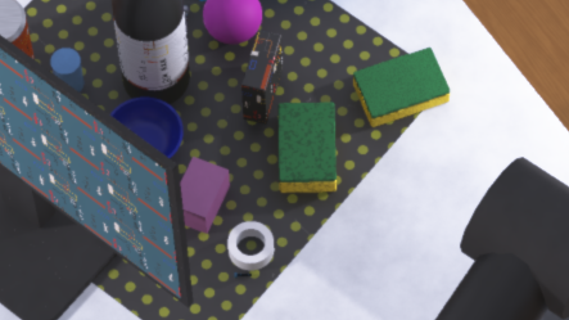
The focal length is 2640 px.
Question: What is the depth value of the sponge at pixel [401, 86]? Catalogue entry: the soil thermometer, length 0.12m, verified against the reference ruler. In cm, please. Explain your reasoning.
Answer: Physical size ≈ 9.5 cm
Endpoints: (361, 100), (441, 73)
Size in the image = √((441 - 361)² + (100 - 73)²) = 84 px
Depth = focal length · physical size / size in the image = 2640 · 9.5 / 84 = 298.6 cm
